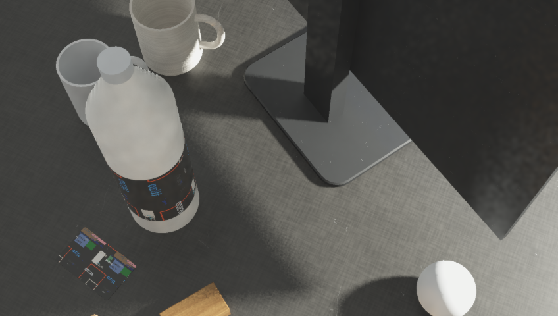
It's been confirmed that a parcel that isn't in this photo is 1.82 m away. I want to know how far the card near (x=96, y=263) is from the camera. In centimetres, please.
88.2 cm.

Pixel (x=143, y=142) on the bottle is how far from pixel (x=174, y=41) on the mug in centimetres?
27.9 cm.

